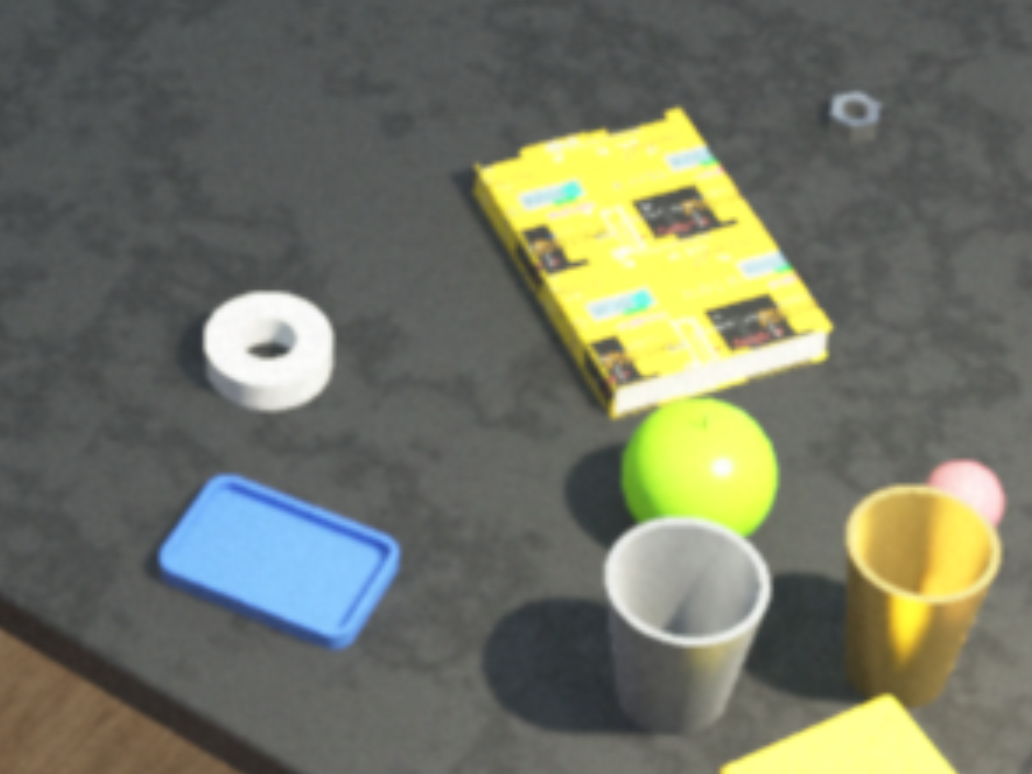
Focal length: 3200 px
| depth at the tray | 158 cm. |
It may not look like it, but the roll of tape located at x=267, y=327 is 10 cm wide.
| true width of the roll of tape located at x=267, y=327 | 10 cm. |
